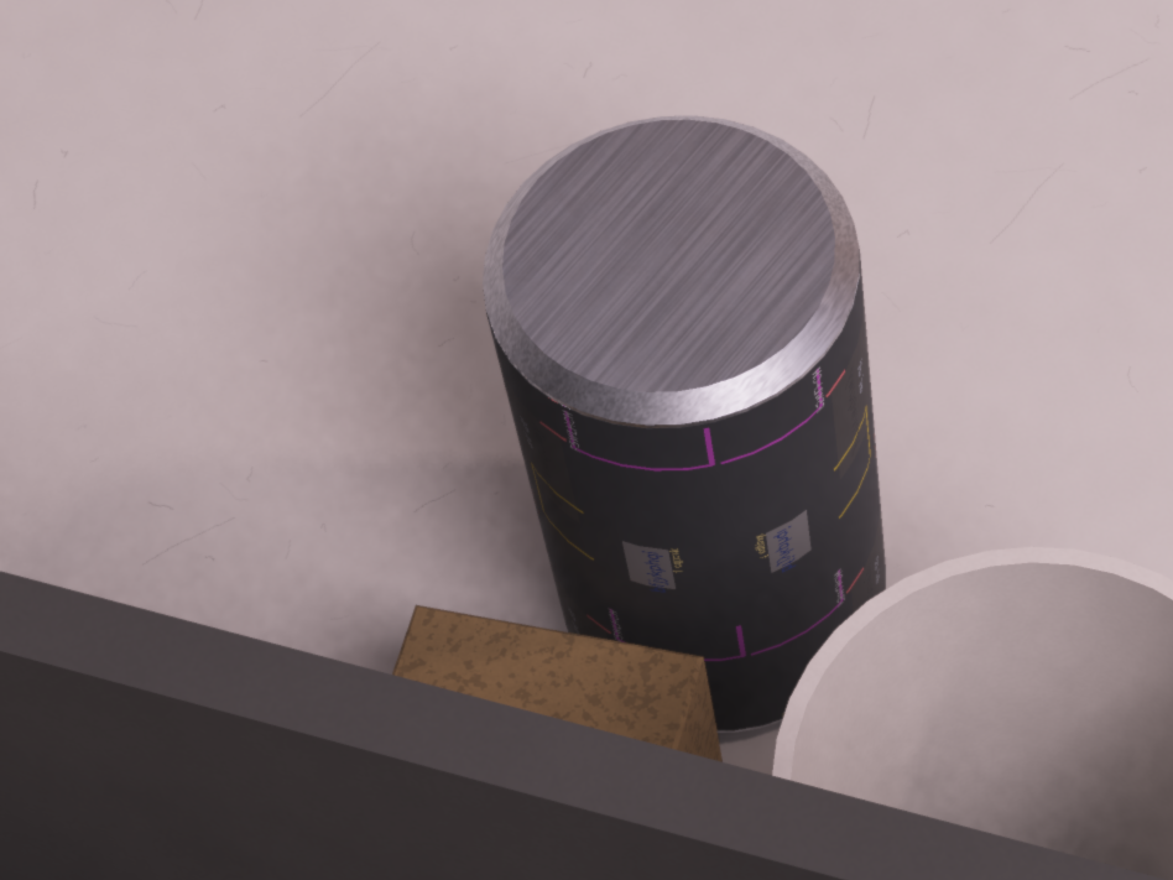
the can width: 6.4 cm
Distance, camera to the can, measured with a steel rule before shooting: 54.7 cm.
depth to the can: 54.7 cm
